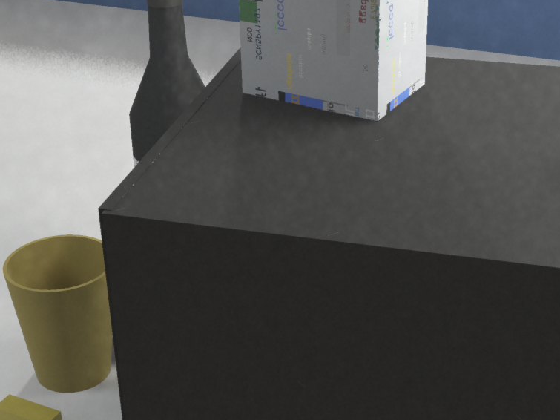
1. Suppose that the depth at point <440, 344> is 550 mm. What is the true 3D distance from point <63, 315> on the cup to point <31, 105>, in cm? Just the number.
64.8
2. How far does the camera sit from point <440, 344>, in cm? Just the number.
55
